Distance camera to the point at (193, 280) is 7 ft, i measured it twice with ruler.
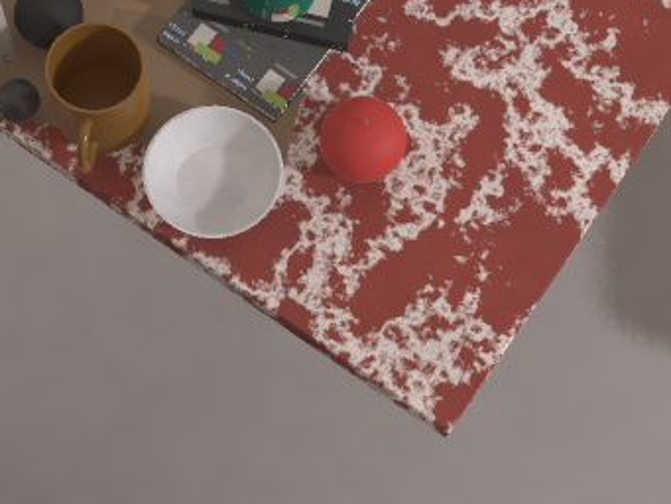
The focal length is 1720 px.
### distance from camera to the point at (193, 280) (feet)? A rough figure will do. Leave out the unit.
7

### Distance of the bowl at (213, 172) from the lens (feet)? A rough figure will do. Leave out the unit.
5

